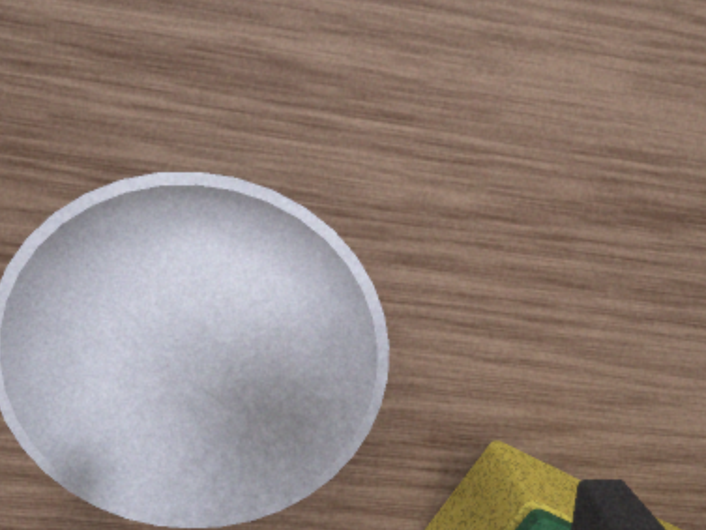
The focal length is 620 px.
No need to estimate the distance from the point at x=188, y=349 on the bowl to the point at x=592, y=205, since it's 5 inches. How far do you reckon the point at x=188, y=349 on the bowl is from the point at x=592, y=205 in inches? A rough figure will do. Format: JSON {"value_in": 5}
